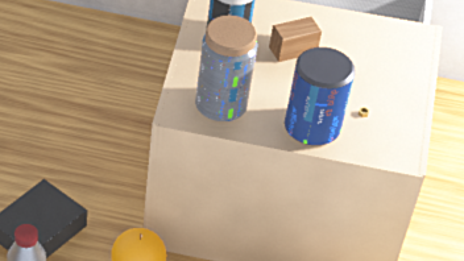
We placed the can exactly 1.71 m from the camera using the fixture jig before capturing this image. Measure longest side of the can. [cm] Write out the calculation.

Distance from the camera = 171.0 cm (given)
Edges: (307, 144), (330, 48)
Apparent span = √((330 - 307)² + (144 - 48)²) = 99 px
Focal length ≈ 1360 px
True span = distance from the camera · apparent span / focal length = 171.0 · 99 / 1360 = 12.4 cm
